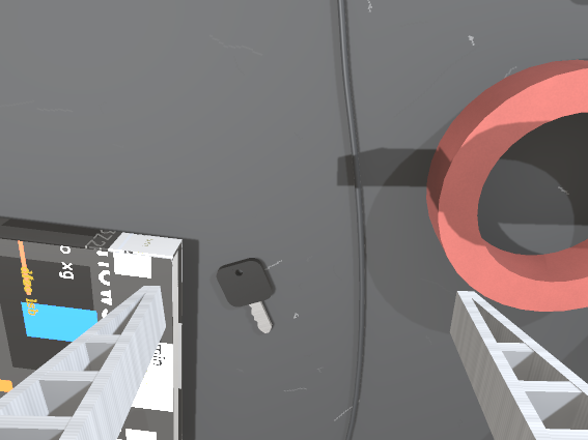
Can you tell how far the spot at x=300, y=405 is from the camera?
10.9 inches from the camera.
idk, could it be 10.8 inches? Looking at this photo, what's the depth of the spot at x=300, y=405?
It's roughly 10.9 inches from the lens.
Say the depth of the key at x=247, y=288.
Its depth is about 9.4 inches.
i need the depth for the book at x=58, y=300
Maybe 9.1 inches.
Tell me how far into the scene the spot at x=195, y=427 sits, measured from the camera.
I'd say 11.4 inches.
